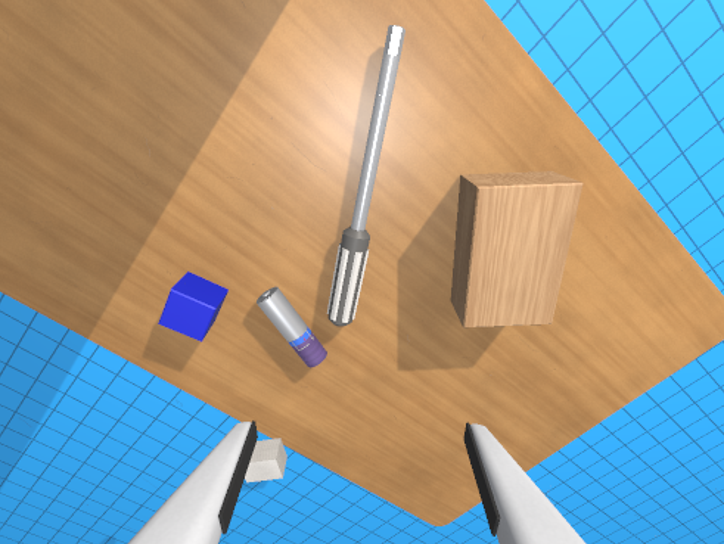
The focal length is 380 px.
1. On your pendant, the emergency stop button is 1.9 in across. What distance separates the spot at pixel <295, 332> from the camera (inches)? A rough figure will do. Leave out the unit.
8
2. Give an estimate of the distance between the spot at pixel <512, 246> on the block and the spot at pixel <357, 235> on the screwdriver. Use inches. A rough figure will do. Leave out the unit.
3
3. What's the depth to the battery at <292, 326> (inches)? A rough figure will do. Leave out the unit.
8
